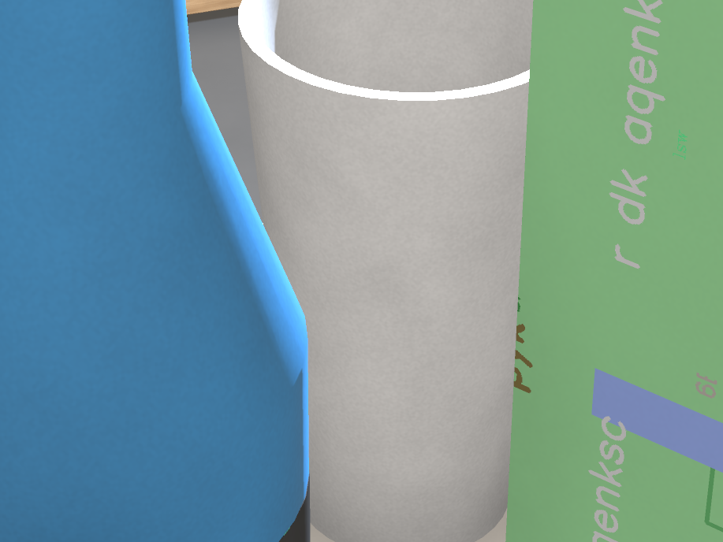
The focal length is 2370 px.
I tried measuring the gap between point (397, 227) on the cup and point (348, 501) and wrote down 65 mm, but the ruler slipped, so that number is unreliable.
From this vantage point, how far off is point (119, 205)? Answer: about 284 mm
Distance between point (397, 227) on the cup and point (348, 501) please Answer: about 74 mm
